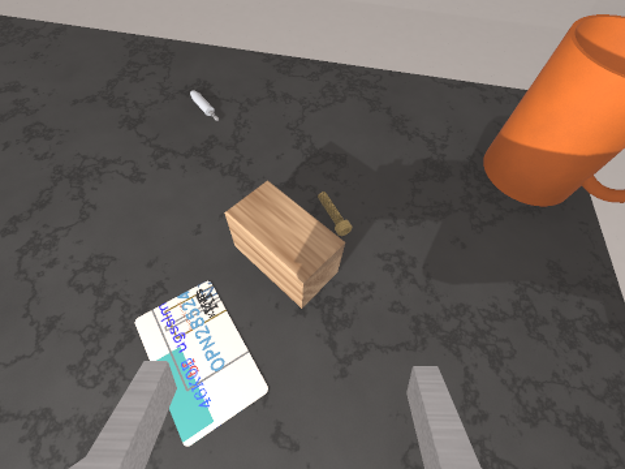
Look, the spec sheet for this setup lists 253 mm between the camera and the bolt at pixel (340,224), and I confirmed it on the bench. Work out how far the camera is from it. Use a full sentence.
The camera sees the bolt at pixel (340,224) at a depth of 253 mm.
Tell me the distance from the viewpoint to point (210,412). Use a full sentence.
Along the camera's viewing axis, point (210,412) is 195 mm out.
